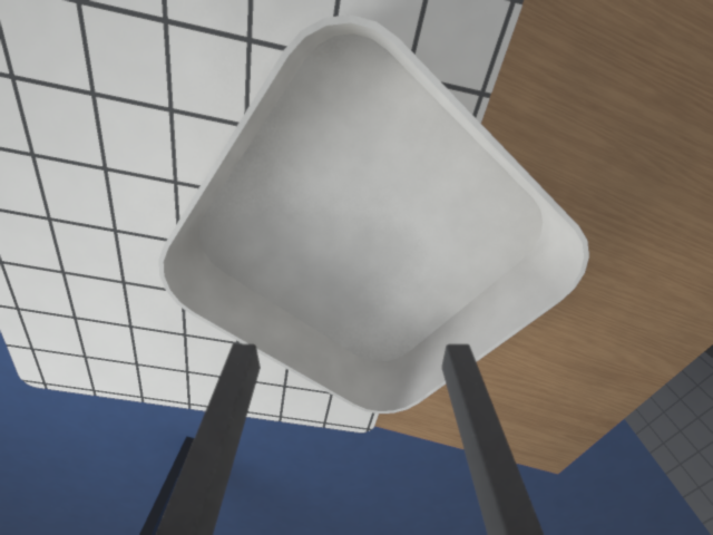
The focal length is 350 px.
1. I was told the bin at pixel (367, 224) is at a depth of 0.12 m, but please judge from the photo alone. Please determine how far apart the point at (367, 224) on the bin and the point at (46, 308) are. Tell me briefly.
Roughly 0.264 m.
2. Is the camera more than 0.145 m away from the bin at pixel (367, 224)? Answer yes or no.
Yes.
